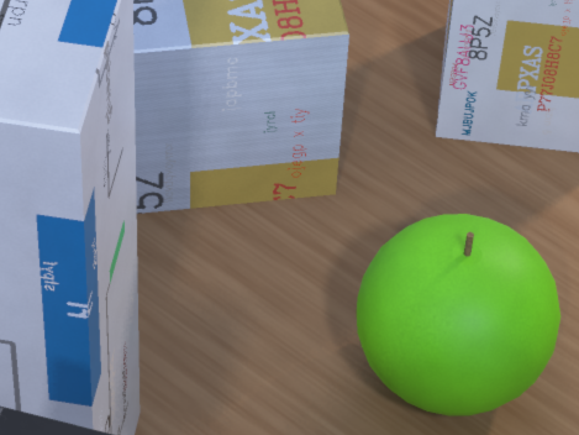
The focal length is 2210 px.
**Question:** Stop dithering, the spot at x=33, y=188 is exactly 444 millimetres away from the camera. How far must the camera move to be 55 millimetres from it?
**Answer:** That comes to 389 millimetres.

